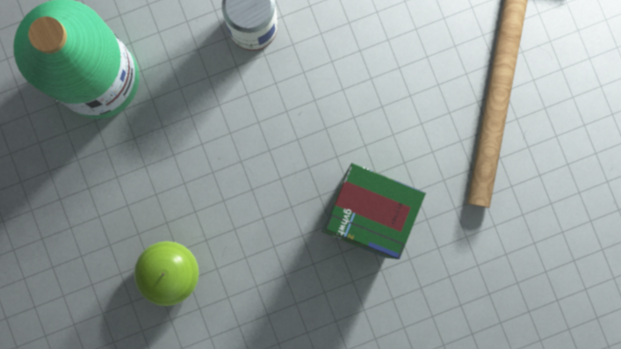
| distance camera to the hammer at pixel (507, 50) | 148 cm |
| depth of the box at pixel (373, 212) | 128 cm |
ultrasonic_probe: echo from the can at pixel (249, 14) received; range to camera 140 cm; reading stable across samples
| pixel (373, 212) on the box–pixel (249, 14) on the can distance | 25 cm |
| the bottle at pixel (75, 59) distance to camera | 126 cm |
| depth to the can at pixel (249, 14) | 140 cm |
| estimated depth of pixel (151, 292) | 147 cm |
